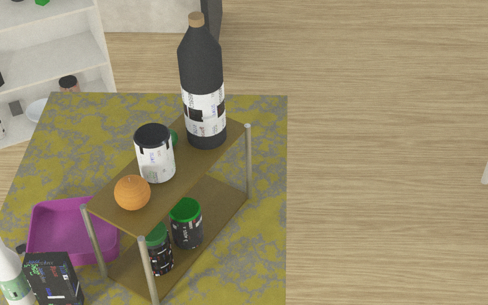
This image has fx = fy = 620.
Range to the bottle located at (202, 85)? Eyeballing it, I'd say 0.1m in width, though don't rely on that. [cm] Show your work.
Real size ≈ 8.5 cm
Edge pixels: (180, 82), (223, 79)
Size in pixels = √((223 - 180)² + (82 - 79)²) = 43 px
Distance from the camera = focal length · real size / size in pixels = 620 · 8.5 / 43 = 122.6 cm
